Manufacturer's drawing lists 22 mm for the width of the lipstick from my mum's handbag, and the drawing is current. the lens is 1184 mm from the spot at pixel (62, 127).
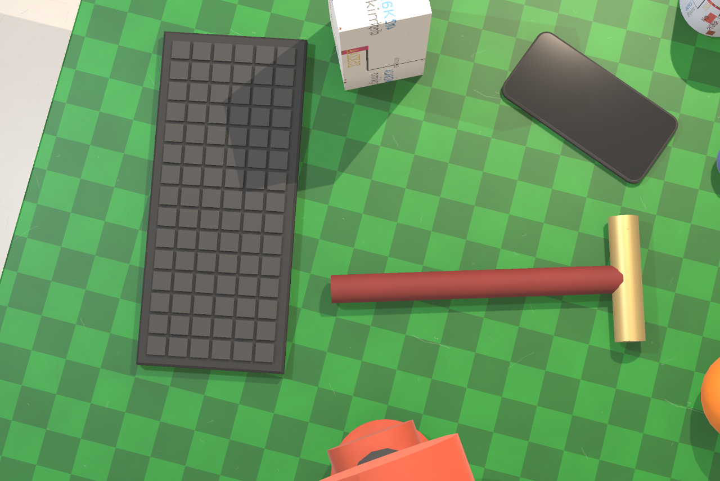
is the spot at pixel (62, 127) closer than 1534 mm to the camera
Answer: Yes.
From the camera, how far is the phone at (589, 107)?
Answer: ~1172 mm.
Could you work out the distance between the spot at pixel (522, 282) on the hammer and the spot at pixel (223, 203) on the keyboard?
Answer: ~273 mm.
